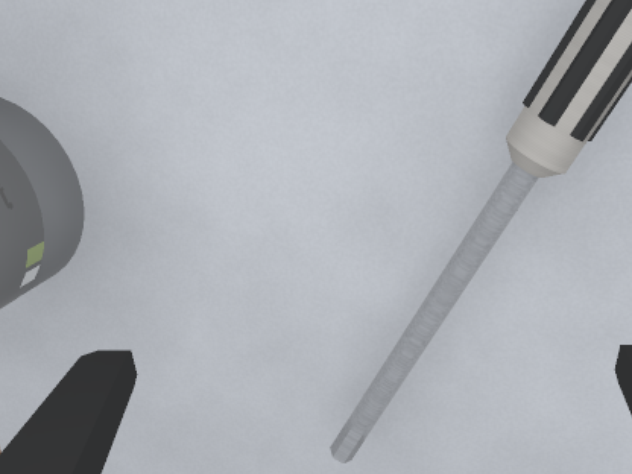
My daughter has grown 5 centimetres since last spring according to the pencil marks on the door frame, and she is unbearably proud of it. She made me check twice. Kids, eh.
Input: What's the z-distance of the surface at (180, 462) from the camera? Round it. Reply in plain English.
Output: The depth is 19 centimetres.
